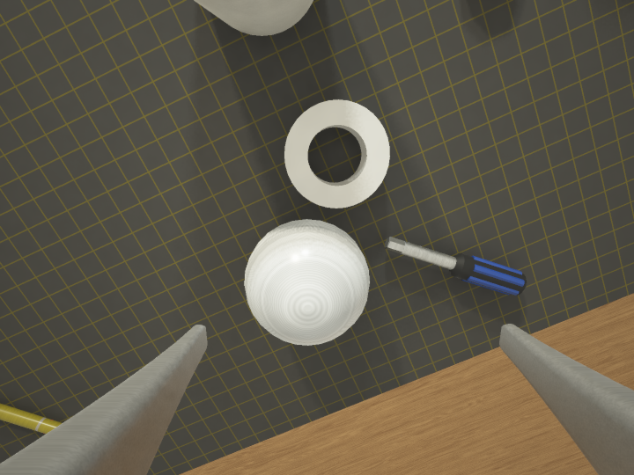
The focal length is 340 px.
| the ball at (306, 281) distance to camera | 0.153 m. |
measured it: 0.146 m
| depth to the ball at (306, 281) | 0.146 m. |
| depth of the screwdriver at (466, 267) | 0.197 m. |
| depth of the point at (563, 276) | 0.217 m. |
